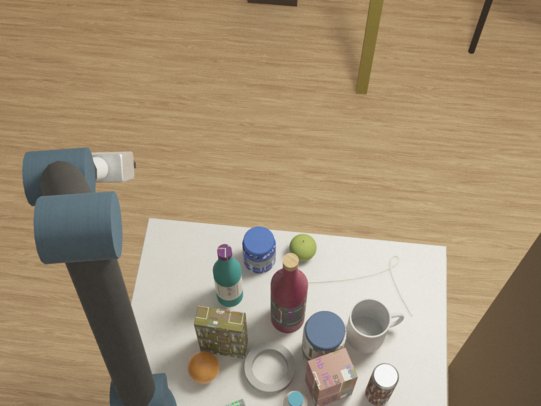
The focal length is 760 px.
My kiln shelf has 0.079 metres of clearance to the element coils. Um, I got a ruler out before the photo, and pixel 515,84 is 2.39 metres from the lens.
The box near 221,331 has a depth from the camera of 1.14 metres.
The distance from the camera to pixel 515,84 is 2.39 metres.
